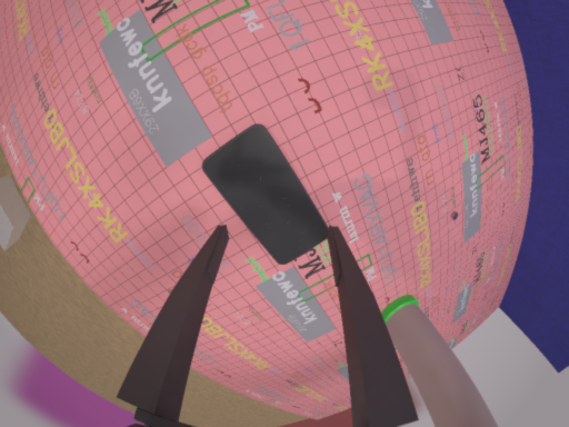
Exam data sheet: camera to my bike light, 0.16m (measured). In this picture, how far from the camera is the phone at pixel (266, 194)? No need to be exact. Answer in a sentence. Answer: That's 0.23m.
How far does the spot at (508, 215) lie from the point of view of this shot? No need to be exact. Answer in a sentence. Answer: I'd say 0.35m.
